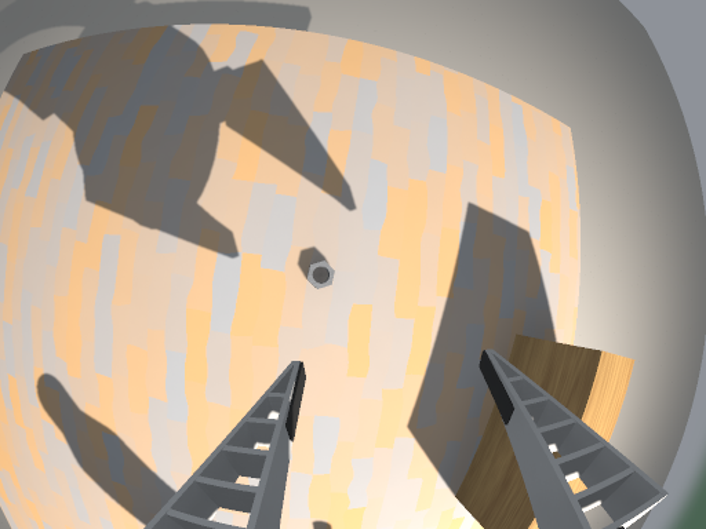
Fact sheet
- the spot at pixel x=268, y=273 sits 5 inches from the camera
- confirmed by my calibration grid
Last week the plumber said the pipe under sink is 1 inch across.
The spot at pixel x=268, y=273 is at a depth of 5 inches.
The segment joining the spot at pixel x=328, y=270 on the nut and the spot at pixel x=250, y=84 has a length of 4 inches.
